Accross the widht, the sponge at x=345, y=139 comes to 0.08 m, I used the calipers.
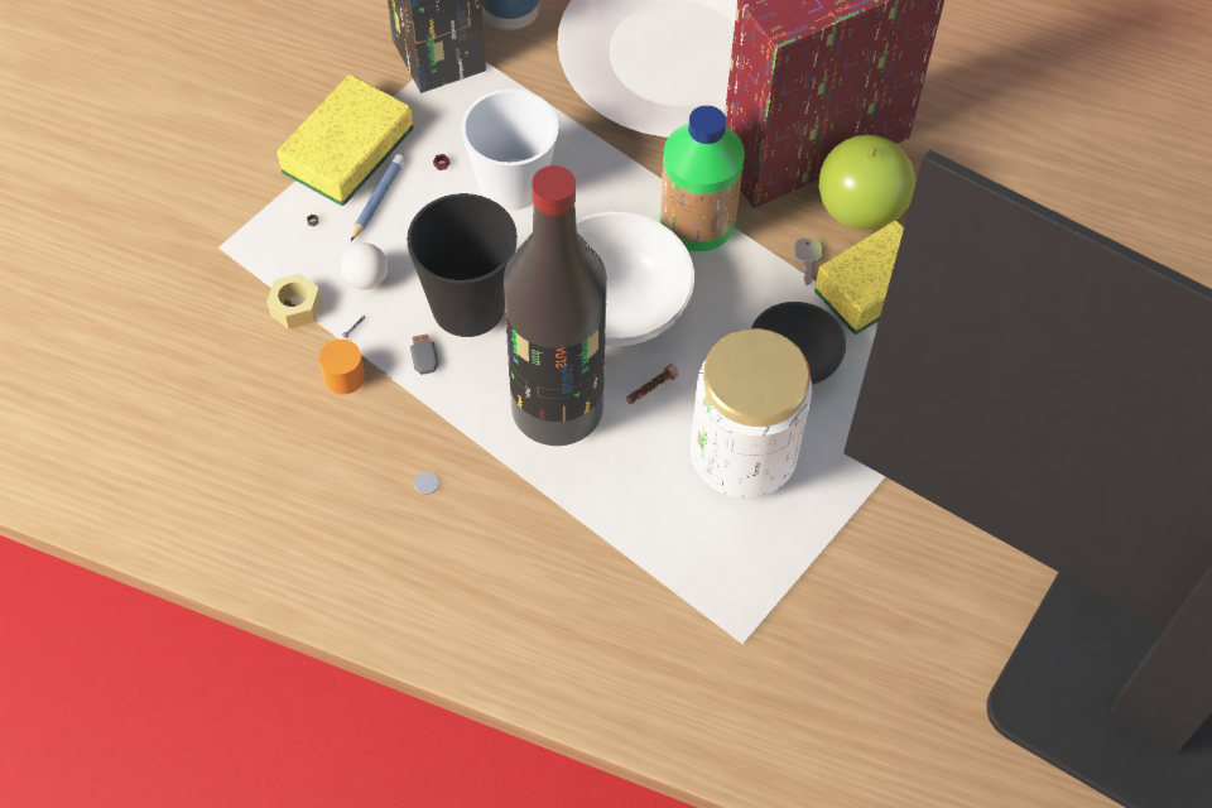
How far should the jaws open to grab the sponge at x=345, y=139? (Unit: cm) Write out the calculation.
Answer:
Actual span ≈ 8.0 cm (as stated)
Answer: 8.0 cm
